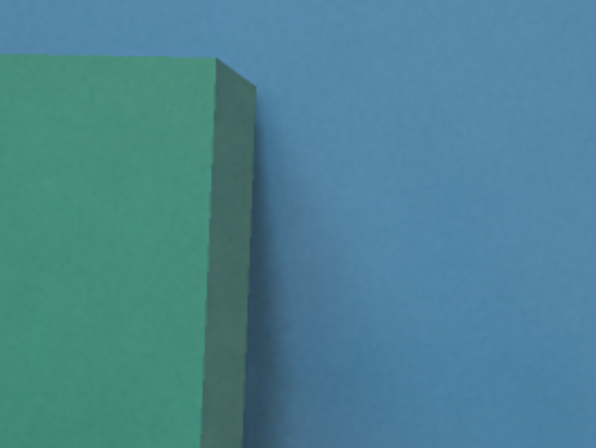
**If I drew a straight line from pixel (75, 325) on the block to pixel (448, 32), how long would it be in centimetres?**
Just about 10.3 cm.

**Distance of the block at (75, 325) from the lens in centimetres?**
Its depth is about 20.1 cm.

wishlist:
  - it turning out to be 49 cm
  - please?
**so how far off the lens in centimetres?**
It's roughly 20.1 cm from the lens.

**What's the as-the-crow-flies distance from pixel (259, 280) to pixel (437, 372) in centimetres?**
4.5 cm

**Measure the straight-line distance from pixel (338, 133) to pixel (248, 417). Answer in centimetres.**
approx 6.7 cm

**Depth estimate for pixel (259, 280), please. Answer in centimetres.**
Around 23.8 cm.

